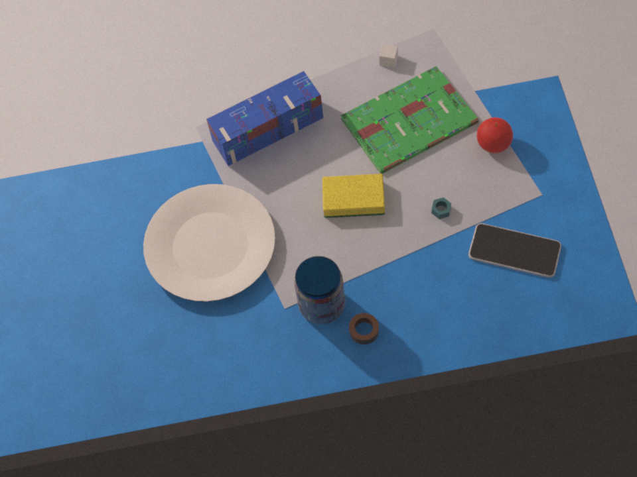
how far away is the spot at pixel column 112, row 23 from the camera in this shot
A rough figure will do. 3.5 metres
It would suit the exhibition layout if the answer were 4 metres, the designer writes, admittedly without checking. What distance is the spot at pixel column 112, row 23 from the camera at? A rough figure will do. 3.5 metres
